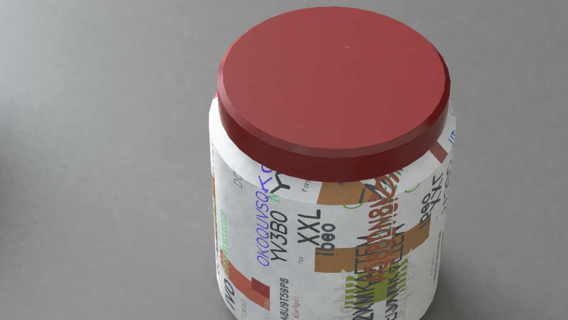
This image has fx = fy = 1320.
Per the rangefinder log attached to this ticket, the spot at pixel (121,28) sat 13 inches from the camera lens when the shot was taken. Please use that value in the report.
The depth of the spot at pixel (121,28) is 13 inches.
